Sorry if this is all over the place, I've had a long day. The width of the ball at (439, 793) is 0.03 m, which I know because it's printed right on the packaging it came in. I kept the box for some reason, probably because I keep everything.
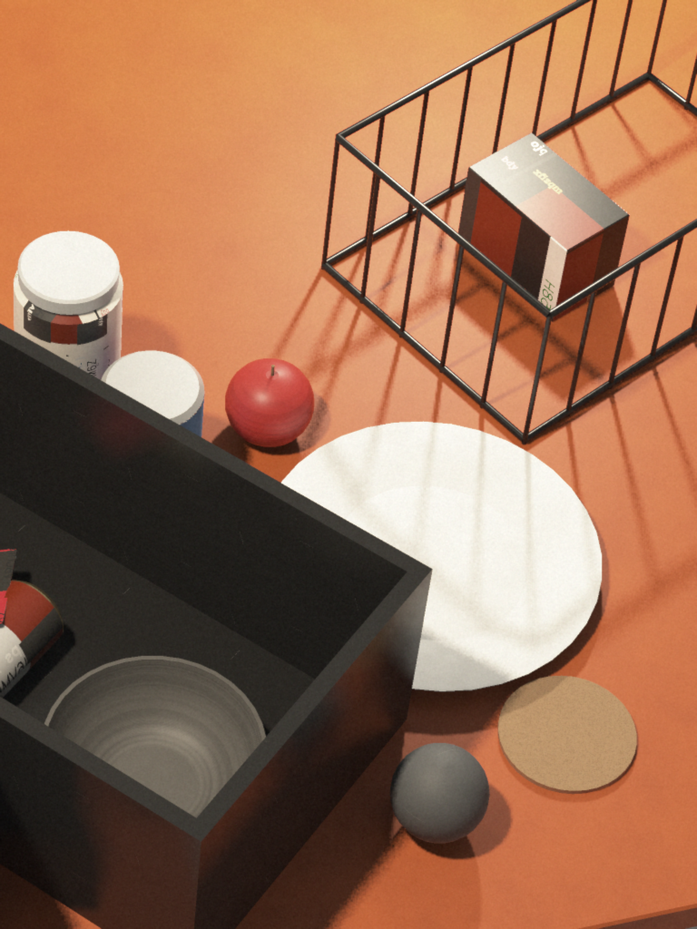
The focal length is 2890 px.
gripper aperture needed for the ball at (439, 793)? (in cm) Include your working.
True size ≈ 3.0 cm (given)
No estimate is needed, so the answer is 3.0 cm.
